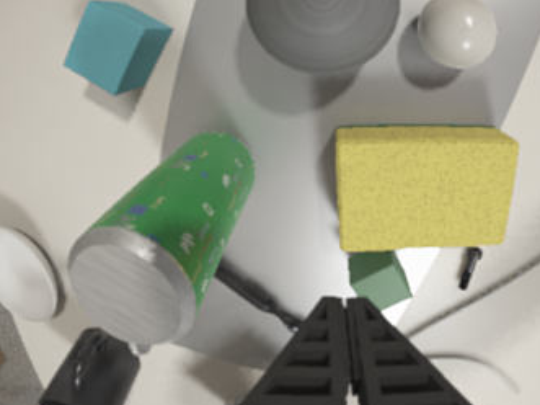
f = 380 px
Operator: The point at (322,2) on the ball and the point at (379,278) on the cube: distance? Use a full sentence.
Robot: In the real scene, the point at (322,2) on the ball and the point at (379,278) on the cube are separated by 165 mm, point to point.
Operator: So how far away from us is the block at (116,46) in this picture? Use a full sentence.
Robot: The camera is separated from the block at (116,46) by 180 mm.
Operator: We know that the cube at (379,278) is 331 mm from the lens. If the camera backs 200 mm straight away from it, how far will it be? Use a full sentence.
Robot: That would be 531 mm.
